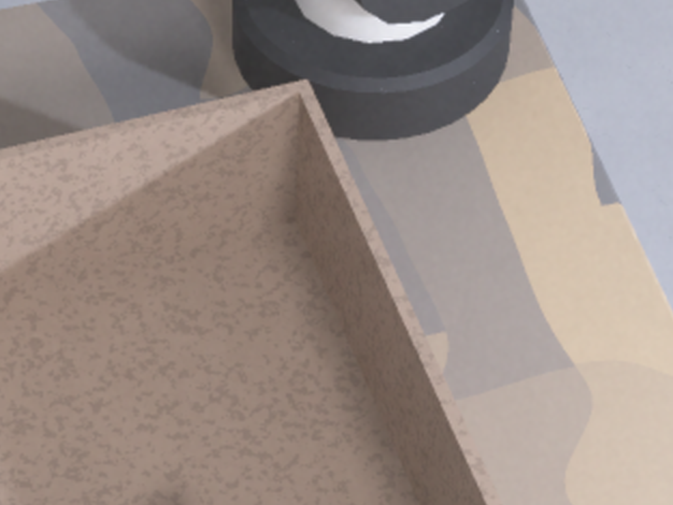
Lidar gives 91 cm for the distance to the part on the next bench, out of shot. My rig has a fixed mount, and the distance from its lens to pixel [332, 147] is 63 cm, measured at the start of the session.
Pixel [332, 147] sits 63 cm from the camera.
